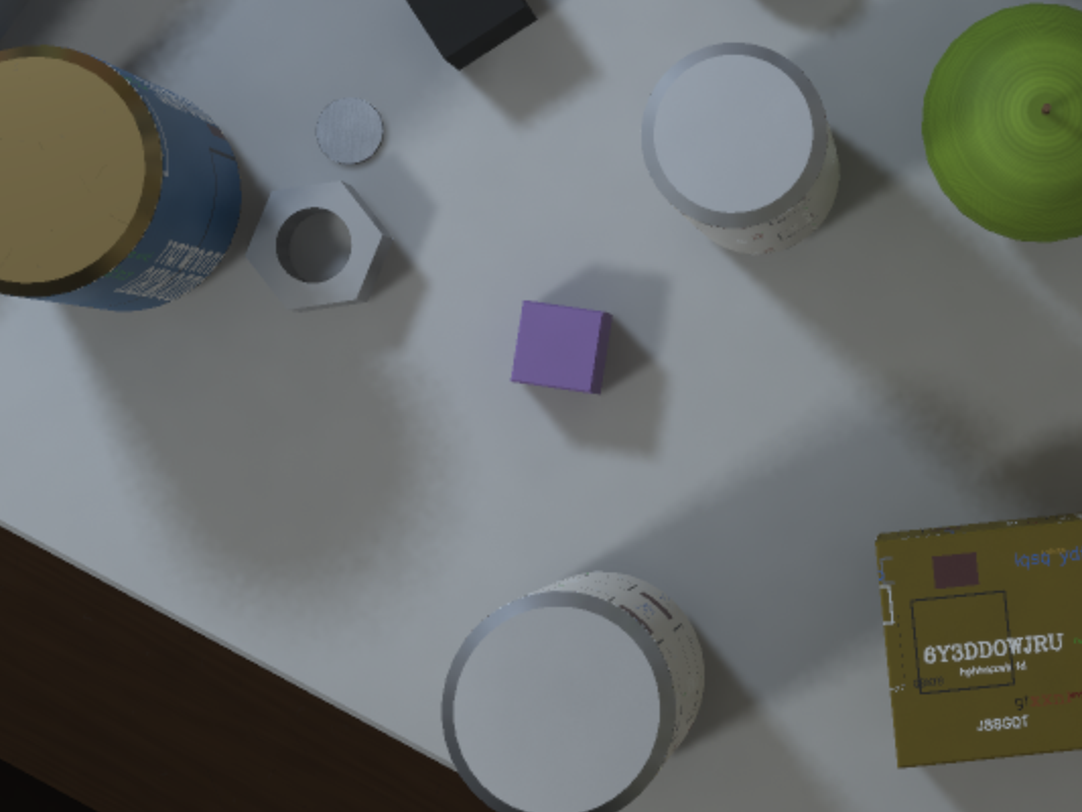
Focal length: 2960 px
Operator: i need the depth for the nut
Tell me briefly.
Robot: Estimated at 0.948 m.
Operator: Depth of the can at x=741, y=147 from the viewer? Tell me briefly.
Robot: Around 0.834 m.
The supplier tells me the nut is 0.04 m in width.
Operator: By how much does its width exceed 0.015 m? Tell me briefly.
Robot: That comes to 0.025 m.
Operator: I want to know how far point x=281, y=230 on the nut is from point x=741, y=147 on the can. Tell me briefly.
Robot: 0.186 m
